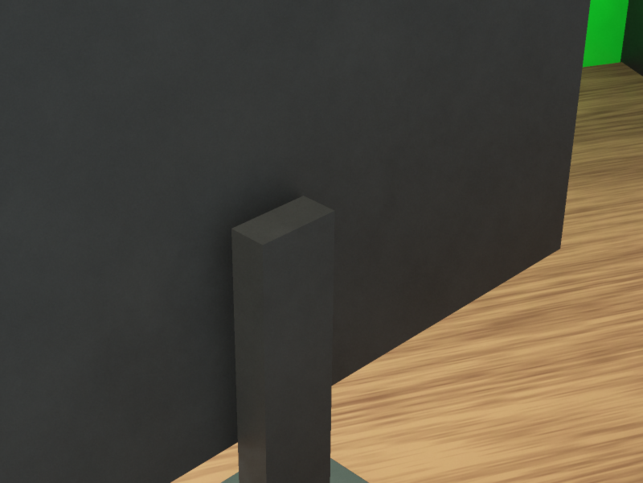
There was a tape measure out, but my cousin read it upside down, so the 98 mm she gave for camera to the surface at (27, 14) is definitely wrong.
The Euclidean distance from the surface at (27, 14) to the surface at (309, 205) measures 219 mm.
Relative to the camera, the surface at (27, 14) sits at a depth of 540 mm.
